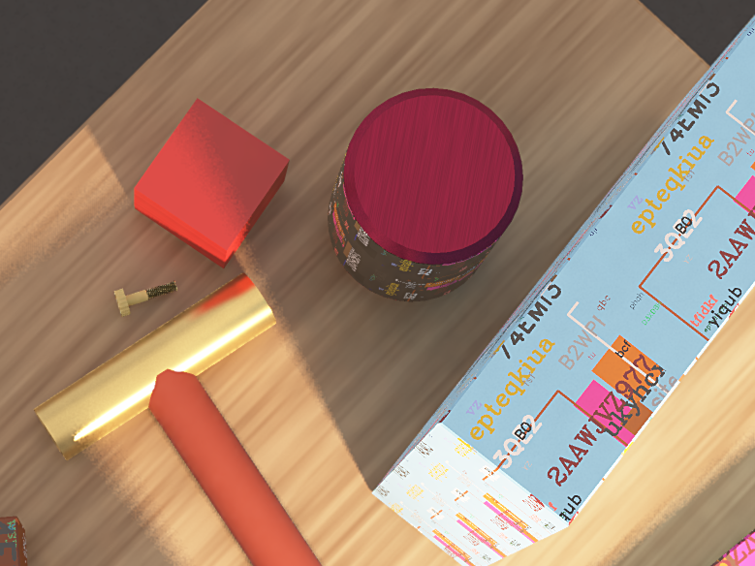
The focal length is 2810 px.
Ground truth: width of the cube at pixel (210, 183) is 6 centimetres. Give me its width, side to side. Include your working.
True span ≈ 6.0 cm (your figure)
So the width is 6.0 cm.
